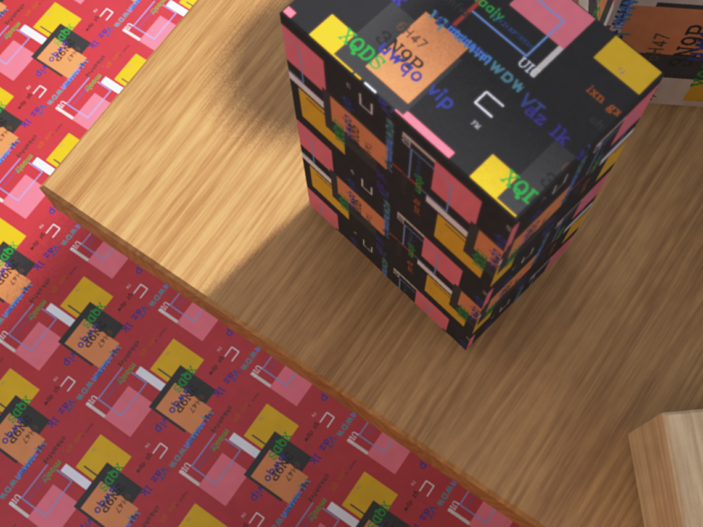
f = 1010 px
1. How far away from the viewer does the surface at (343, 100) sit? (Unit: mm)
It's about 315 mm away.
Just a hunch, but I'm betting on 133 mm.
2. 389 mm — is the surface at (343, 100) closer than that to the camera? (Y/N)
Y
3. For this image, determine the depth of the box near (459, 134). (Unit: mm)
287 mm.
